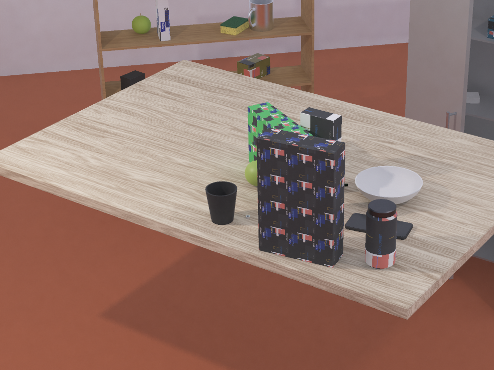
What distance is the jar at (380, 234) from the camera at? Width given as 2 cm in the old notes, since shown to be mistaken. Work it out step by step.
Actual size ≈ 6.6 cm
Opposite edges: (366, 233), (396, 234)
Size in pixels = √((396 − 366)² + (234 − 233)²) = 30 px
Focal length ≈ 1160 px
Distance = focal length × actual size / size in pixels = 1160 × 6.6 / 30 = 255.2 cm
